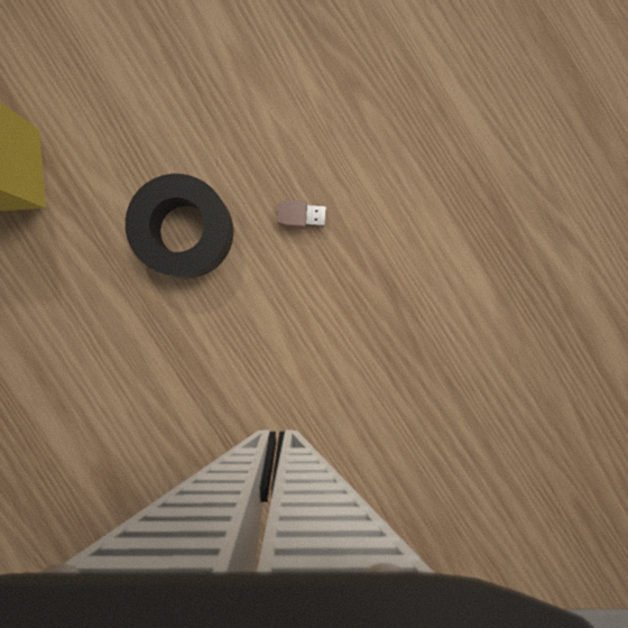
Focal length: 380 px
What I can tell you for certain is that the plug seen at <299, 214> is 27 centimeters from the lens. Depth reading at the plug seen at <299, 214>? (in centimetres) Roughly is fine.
27 centimeters.
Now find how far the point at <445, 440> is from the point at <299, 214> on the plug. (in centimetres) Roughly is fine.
20 centimeters
